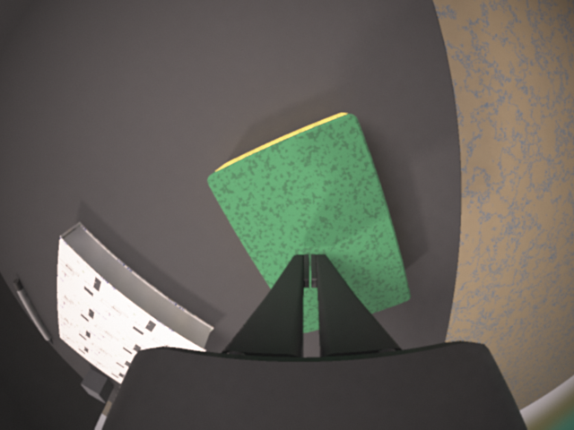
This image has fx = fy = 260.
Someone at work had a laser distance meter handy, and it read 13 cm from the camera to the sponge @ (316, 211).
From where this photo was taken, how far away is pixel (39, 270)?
22.8 cm

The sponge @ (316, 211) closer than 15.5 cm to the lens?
yes

